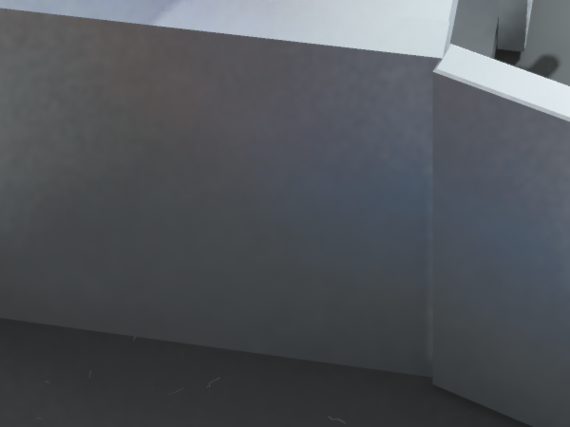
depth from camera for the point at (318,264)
Roughly 71.6 cm
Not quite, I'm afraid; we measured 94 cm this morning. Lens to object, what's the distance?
94 cm
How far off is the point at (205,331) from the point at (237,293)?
Roughly 5.3 cm
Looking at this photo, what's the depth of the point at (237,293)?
Roughly 98.2 cm
